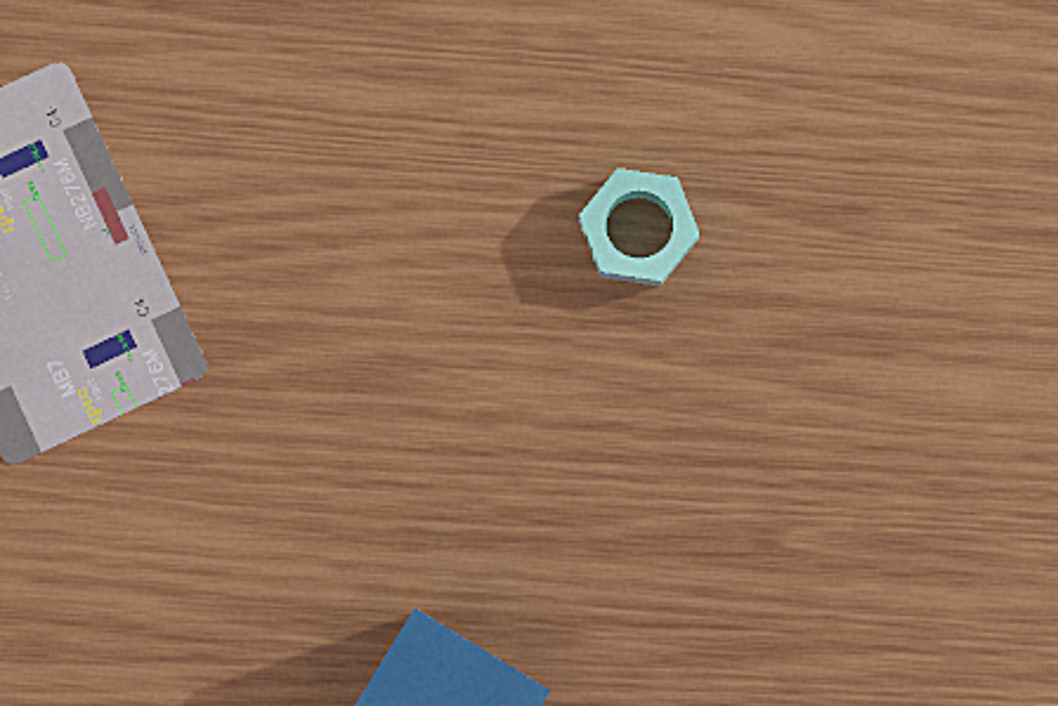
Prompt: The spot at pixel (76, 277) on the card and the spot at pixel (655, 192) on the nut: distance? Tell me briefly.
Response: Estimated: 14.3 cm.

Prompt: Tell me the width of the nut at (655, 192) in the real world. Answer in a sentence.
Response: I'd say 2.5 cm.

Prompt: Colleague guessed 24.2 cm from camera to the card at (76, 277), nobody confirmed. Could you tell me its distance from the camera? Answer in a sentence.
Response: It's roughly 87.7 cm from the lens.

